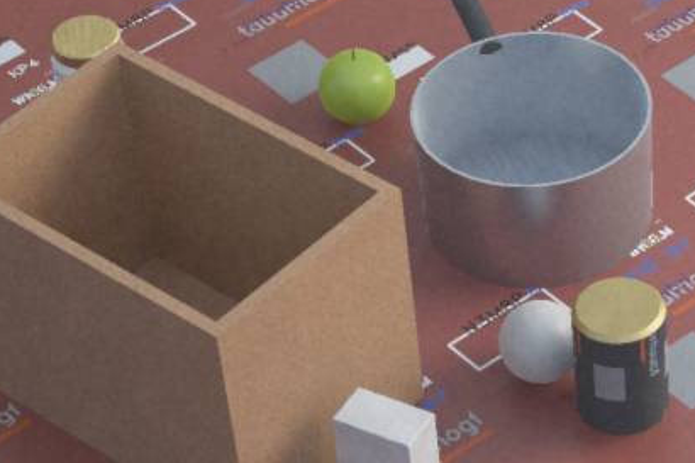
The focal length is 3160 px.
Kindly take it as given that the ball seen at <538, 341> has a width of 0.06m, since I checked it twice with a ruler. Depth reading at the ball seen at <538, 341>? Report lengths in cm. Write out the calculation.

Actual size ≈ 6.0 cm, as given
Edges: (499, 344), (571, 339)
Size in pixels = √((571 − 499)² + (344 − 339)²) = 72 px
Distance from the camera = focal length × actual size ÷ size in pixels = 3160 × 6.0 ÷ 72 = 263.3 cm
